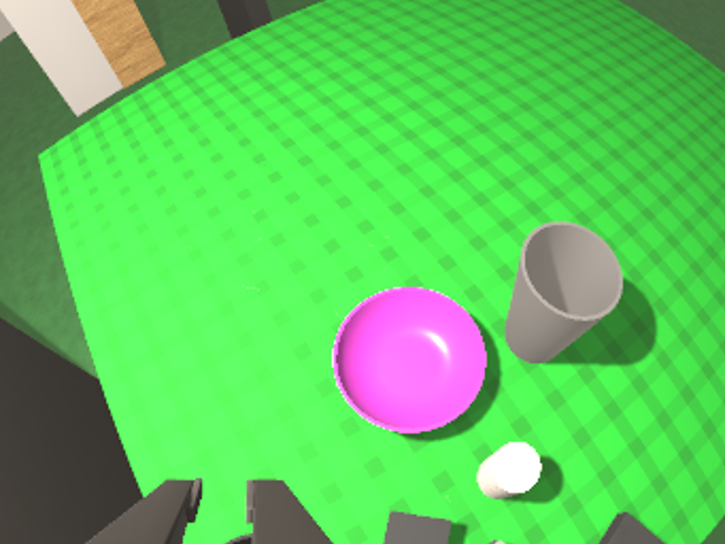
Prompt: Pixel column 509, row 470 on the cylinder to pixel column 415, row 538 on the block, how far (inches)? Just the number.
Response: 3.3

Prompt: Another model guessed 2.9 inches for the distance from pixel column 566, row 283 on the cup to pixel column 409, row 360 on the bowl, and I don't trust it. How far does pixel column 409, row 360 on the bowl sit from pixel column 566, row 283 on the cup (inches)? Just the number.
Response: 6

